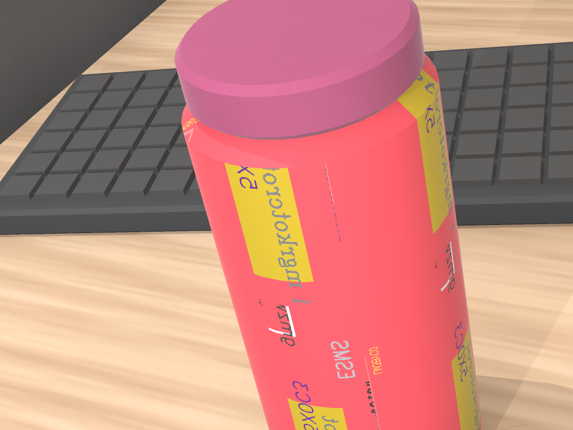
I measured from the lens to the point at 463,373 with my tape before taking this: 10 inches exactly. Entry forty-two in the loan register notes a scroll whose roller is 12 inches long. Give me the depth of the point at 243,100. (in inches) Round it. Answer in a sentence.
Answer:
That's 8 inches.
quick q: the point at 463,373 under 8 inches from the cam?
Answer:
no
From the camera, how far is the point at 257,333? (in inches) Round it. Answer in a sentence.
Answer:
The depth is 9 inches.
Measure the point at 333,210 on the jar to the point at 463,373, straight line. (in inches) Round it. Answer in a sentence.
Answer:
I get 3 inches.
